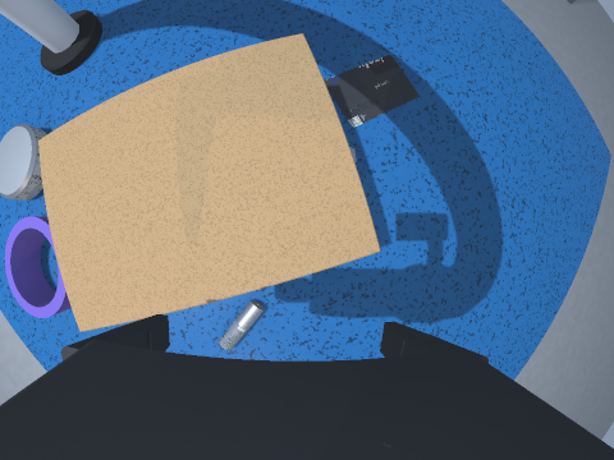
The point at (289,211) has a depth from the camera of 15.9 centimeters.
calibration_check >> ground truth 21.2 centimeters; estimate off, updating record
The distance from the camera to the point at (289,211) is 21.2 centimeters.
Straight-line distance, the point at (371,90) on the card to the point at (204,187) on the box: 25.6 centimeters.
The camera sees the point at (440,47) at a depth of 34.9 centimeters.
